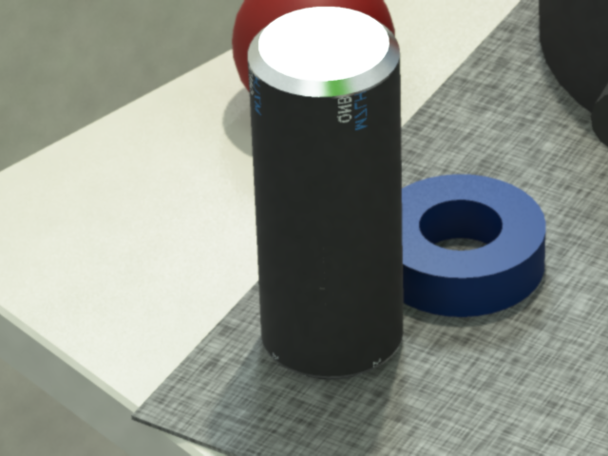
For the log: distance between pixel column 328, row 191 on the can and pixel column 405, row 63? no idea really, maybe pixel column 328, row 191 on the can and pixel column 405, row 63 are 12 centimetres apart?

23.2 centimetres

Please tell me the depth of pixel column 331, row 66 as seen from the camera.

104.7 centimetres

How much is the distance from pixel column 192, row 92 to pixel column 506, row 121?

13.3 centimetres

